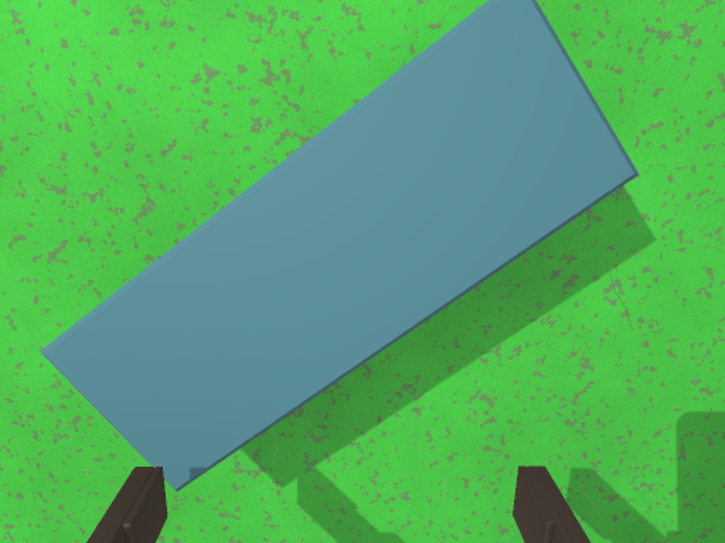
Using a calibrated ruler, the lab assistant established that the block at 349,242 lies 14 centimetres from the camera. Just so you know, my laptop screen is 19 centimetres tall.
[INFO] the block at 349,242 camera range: 14 centimetres
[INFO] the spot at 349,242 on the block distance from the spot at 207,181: 7 centimetres
